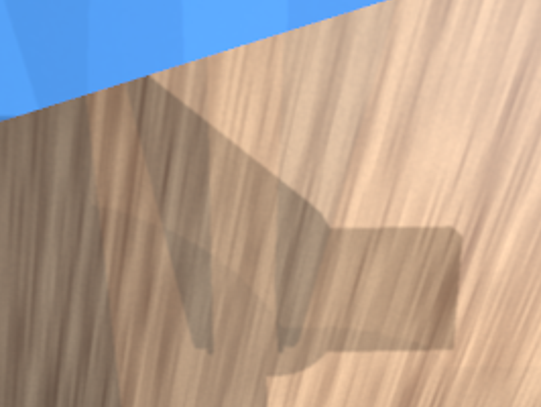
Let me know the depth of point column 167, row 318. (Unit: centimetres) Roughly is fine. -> I'd say 13 cm.
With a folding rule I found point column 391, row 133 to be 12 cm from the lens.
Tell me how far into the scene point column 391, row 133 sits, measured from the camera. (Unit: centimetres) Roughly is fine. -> It's 12 cm.
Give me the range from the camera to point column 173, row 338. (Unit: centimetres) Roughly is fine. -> It's 14 cm away.
